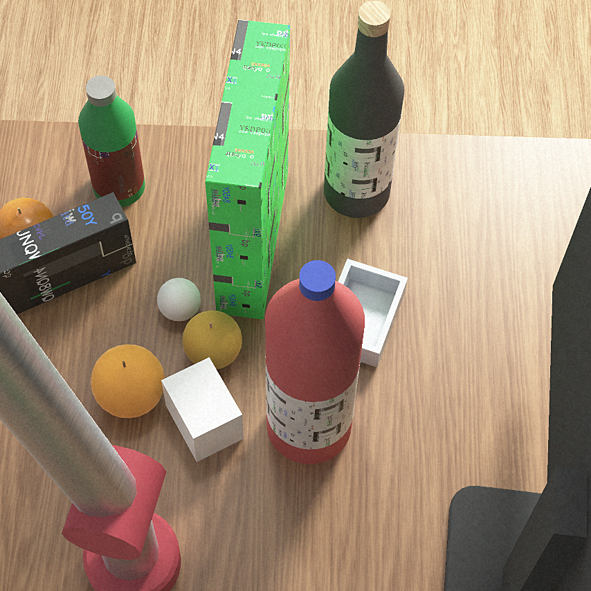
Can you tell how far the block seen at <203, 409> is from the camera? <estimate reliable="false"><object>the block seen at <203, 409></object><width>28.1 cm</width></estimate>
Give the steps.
Real size: about 6.2 cm
Opposite edges: (175, 423), (229, 394)
Size in pixels = sqrt((229 - 175)^2 + (423 - 394)^2) = 61 px
Focal length: about 1300 px
Distance from the camera = focal length * real size / size in pixels = 1300 * 6.2 / 61 = 132.1 cm
